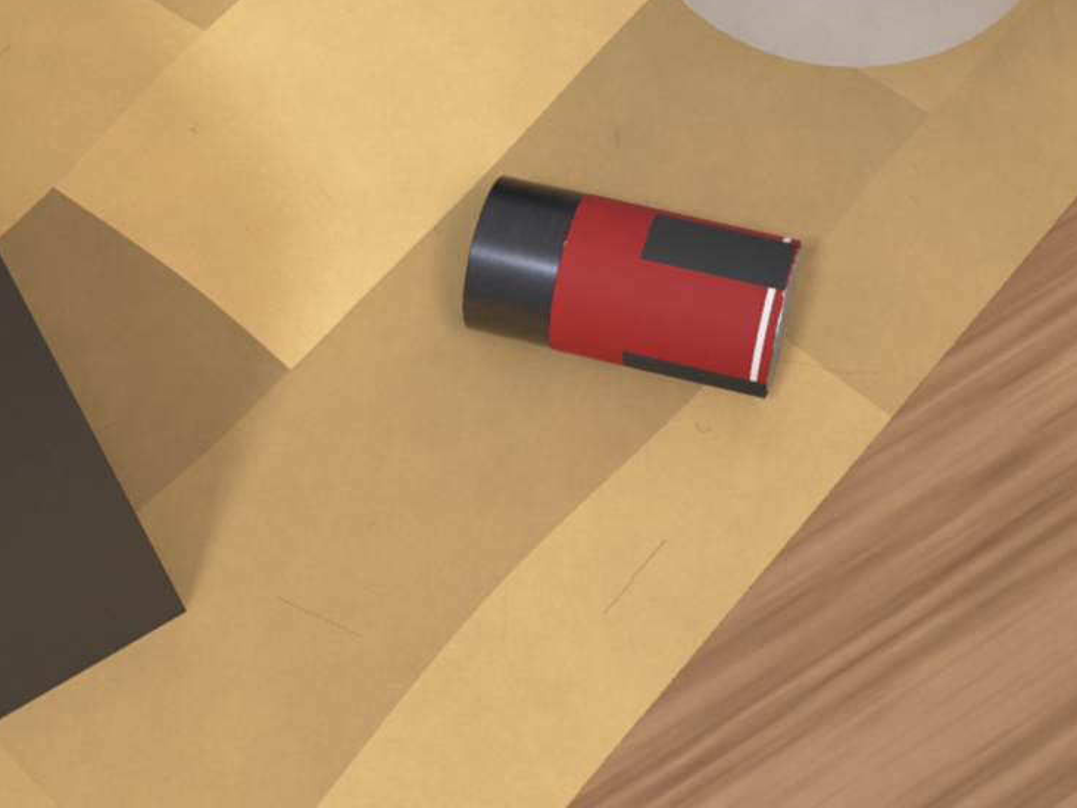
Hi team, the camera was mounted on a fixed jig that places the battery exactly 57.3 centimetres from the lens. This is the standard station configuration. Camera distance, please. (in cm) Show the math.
Distance = 57.3 cm (your figure)
Answer: 57.3 cm
